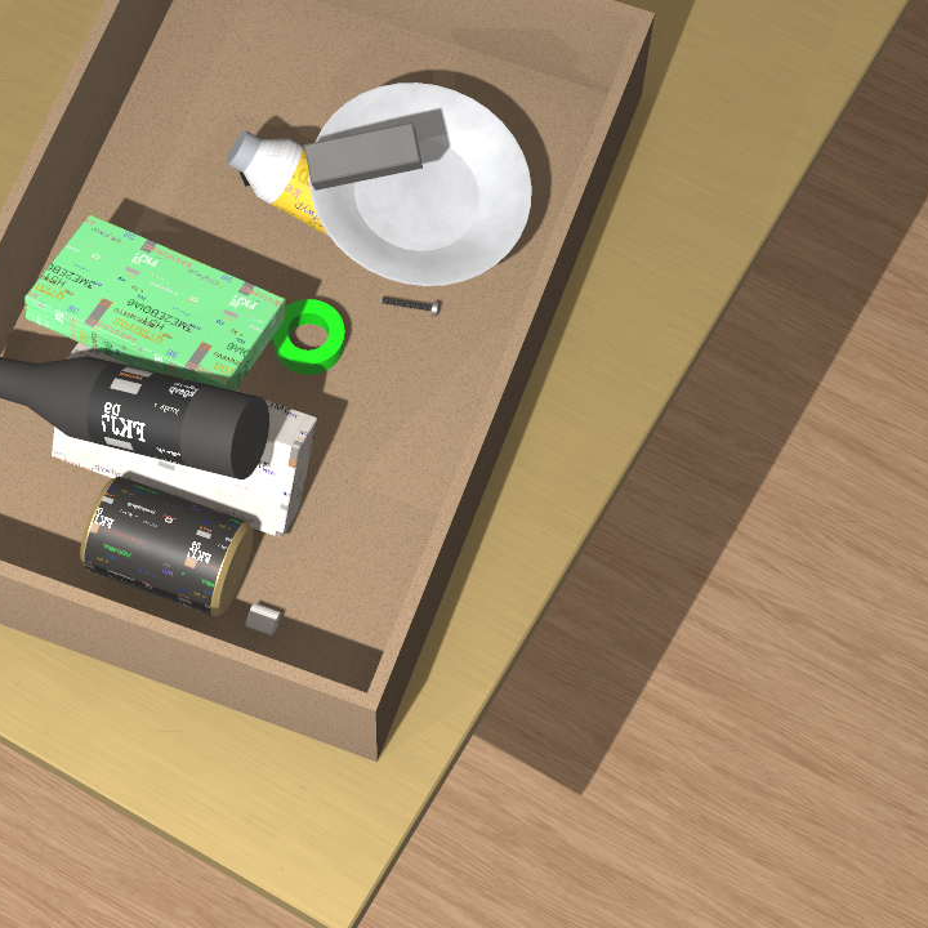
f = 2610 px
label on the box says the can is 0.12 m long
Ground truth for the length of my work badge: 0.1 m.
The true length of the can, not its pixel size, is 0.12 m.
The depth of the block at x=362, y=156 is 1.95 m.
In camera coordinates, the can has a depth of 1.88 m.
